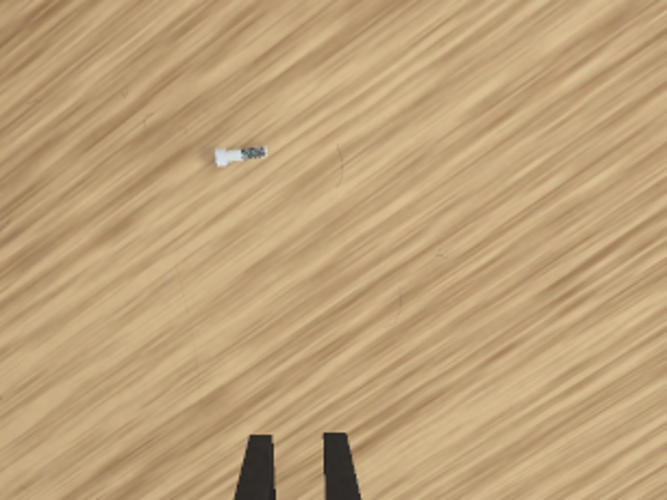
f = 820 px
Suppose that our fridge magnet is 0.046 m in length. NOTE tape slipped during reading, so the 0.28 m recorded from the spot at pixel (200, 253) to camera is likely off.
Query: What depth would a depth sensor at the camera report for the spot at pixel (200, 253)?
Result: 0.364 m
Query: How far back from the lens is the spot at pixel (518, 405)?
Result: 0.401 m
